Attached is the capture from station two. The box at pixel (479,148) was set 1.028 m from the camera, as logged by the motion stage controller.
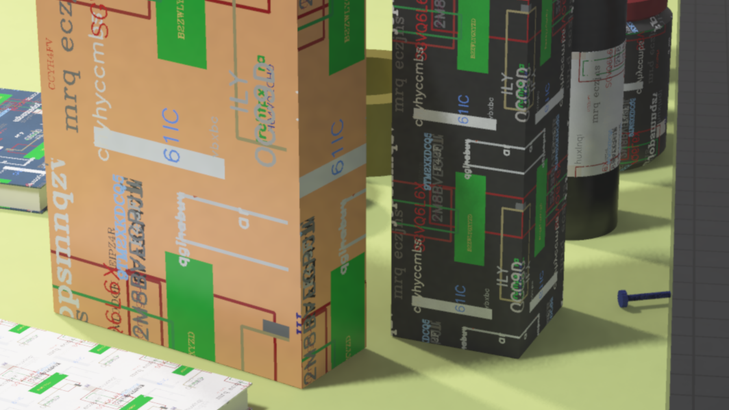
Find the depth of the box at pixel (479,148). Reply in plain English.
The box at pixel (479,148) has a depth from the camera of 1.028 m.
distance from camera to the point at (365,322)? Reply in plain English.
The point at (365,322) is at a depth of 1.066 m.
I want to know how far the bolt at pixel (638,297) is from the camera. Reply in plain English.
The distance between the lens and the bolt at pixel (638,297) is 1.113 m.
